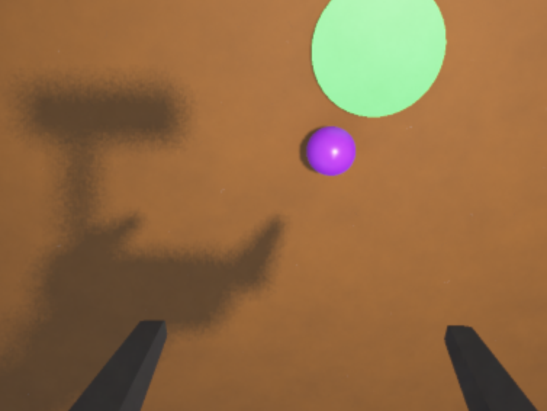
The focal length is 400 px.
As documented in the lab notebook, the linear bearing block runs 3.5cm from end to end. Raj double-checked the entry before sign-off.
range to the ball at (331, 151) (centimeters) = 29.9
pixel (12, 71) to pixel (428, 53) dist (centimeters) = 32.6
